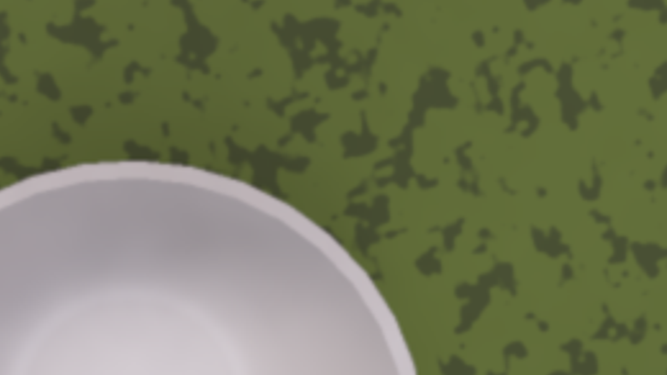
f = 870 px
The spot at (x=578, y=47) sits 0.2 meters from the camera.
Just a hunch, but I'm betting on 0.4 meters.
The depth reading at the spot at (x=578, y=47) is 0.2 meters.
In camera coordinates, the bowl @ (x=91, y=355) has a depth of 0.181 meters.
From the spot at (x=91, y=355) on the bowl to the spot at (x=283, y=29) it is 0.081 meters.
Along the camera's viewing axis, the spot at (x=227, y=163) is 0.186 meters out.
